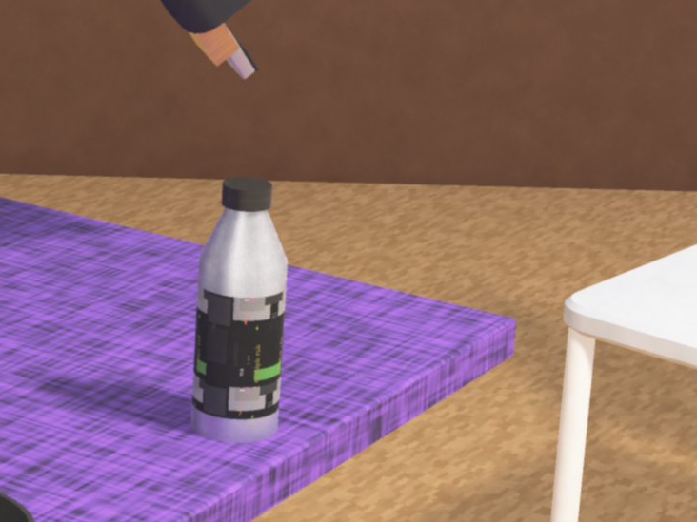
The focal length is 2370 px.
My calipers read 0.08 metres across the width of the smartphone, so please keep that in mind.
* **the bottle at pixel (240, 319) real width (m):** 0.05
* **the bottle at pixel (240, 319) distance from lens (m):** 1.41
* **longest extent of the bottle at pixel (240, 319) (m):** 0.16
